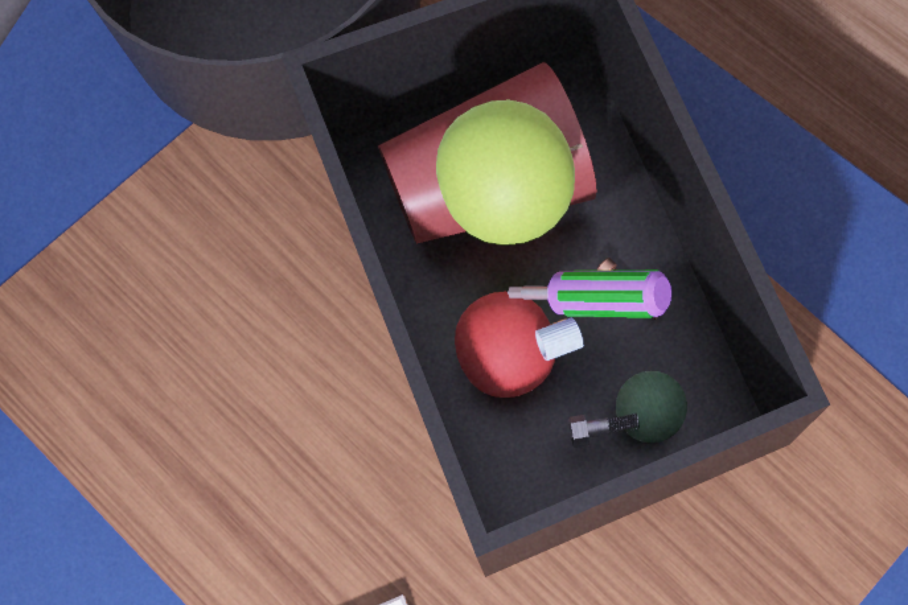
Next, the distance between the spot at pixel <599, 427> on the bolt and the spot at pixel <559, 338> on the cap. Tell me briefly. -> roughly 5.8 cm
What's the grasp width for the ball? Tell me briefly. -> About 4.1 cm.
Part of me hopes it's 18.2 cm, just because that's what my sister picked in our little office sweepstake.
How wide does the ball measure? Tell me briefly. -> 4.1 cm
